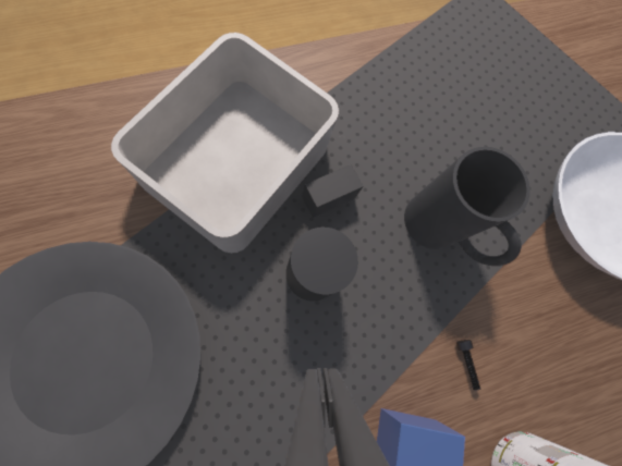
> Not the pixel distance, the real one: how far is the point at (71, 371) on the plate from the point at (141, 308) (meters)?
0.08
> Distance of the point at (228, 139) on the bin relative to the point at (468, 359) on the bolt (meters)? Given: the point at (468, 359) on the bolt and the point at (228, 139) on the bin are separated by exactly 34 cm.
0.34
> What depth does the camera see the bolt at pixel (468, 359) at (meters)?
0.351
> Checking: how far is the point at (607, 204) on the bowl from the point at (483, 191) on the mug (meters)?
0.194
